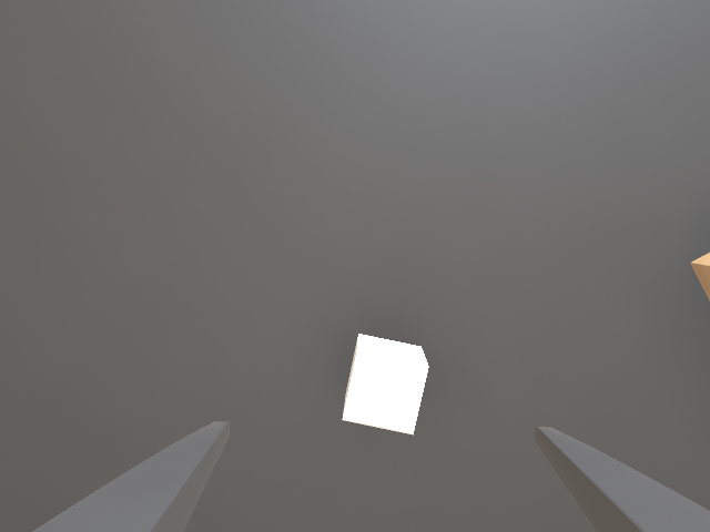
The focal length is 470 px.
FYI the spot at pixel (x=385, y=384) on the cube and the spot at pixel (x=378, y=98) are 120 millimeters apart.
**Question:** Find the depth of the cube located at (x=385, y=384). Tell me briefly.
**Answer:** It's 186 millimeters away.

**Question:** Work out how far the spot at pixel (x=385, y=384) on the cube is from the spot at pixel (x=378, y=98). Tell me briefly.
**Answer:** 120 millimeters, as you mentioned.

